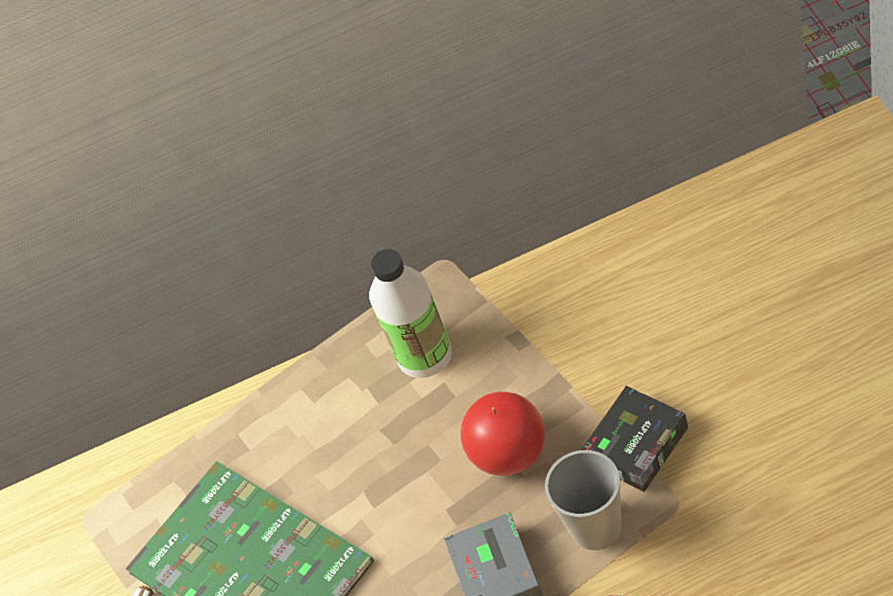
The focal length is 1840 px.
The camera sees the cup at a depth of 5.8 ft.
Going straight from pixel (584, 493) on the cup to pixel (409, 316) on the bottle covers 0.8 ft.
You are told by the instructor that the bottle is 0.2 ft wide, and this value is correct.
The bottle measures 0.2 ft across.
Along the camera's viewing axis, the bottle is 6.4 ft out.
